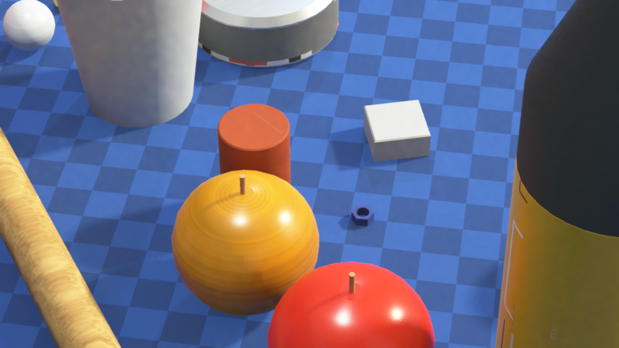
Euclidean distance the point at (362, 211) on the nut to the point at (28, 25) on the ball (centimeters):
22
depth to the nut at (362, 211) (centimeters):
77.5
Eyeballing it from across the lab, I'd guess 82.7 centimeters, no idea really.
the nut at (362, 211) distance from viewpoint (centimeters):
77.5
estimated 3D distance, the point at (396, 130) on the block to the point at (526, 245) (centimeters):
22.7
